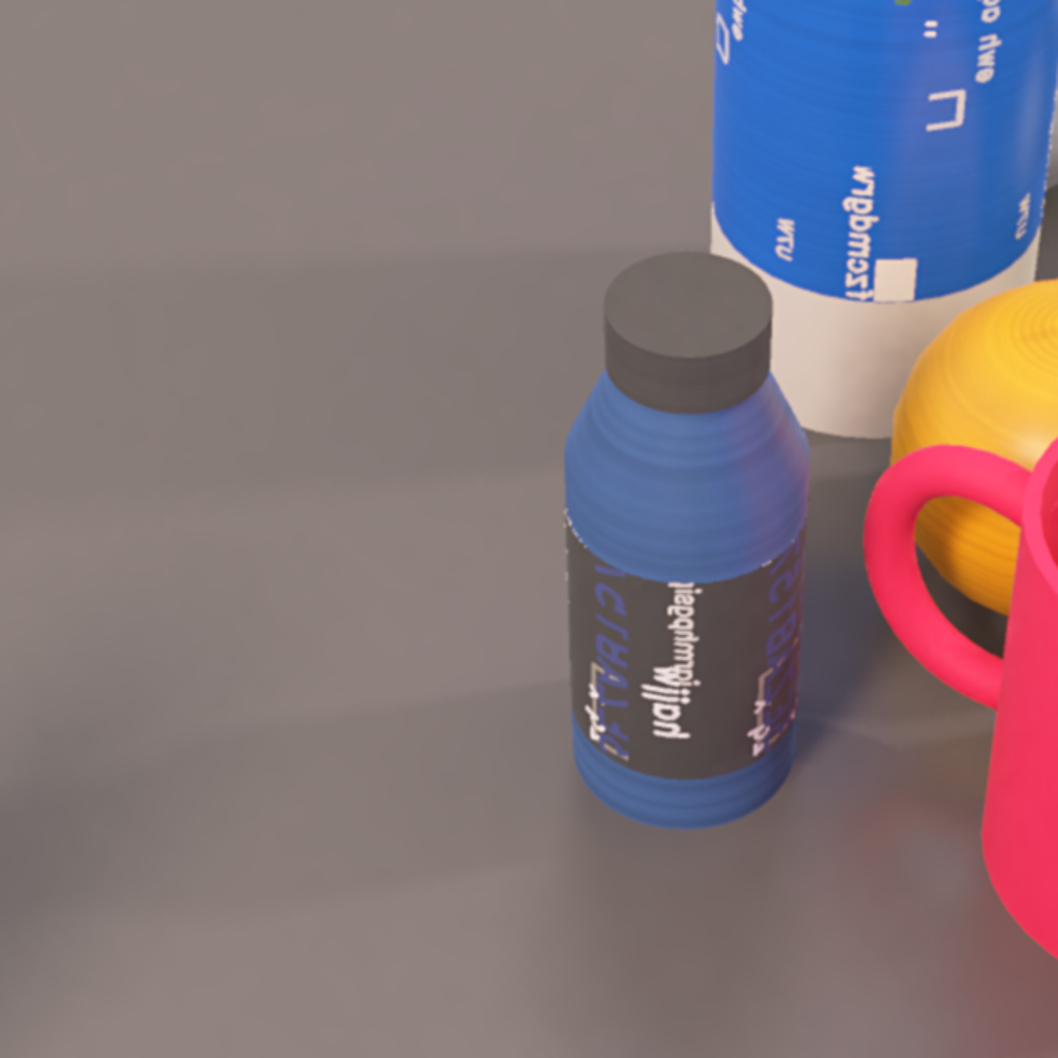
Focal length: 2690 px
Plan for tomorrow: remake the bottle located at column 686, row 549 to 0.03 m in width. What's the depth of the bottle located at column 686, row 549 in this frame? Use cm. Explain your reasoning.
Physical size ≈ 4.4 cm
Endpoints: (566, 540), (805, 540)
Size in the image = 805 − 566 = 239 px
Distance from the camera = focal length × physical size ÷ size in the image = 2690 × 4.4 ÷ 239 = 49.5 cm
